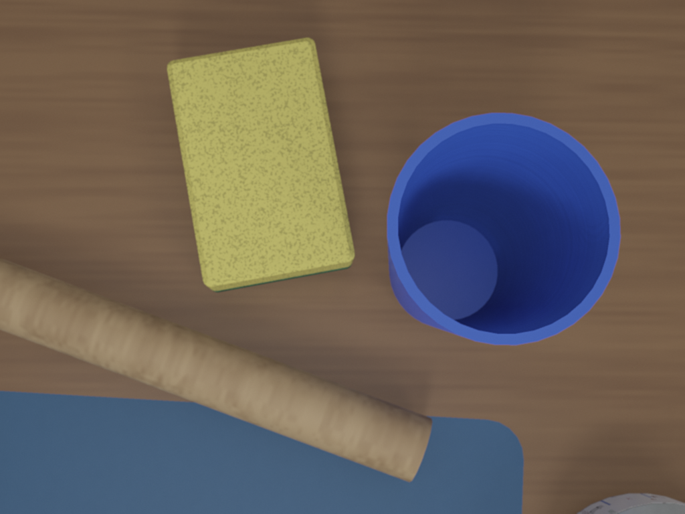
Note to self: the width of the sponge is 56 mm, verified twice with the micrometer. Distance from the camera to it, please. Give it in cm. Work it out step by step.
True size ~ 5.6 cm (as stated)
Edge pixels: (186, 178), (335, 152)
Size in pixels = sqrt((335 - 186)**2 + (178 - 152)**2) = 151 px
Focal length ~ 920 px
Distance from the camera = focal length * true size / size in pixels = 920 * 5.6 / 151 = 34.1 cm
